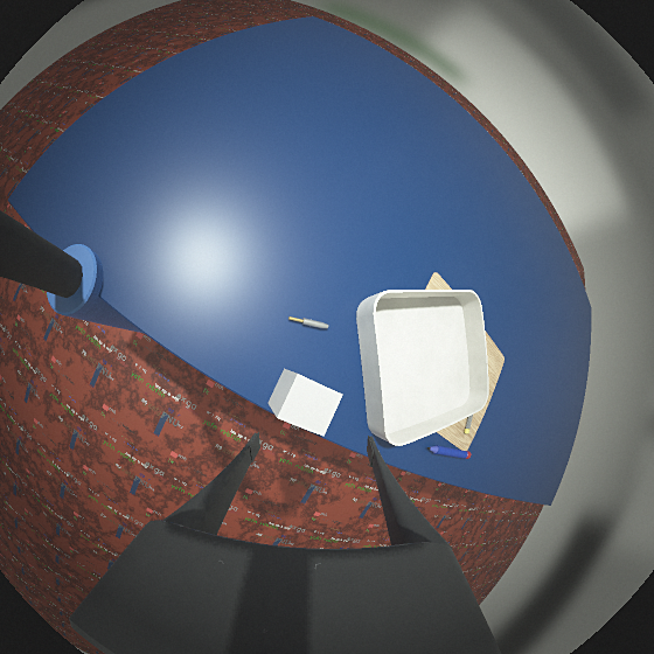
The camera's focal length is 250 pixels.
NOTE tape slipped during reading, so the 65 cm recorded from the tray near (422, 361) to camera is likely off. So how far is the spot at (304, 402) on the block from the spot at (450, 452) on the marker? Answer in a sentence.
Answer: The spot at (304, 402) on the block and the spot at (450, 452) on the marker are 29.7 cm apart.
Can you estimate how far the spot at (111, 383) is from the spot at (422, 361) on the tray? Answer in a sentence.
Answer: The segment joining the spot at (422, 361) on the tray and the spot at (111, 383) has a length of 123 cm.
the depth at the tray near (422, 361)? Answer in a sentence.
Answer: Along the camera's viewing axis, the tray near (422, 361) is 35.9 cm out.
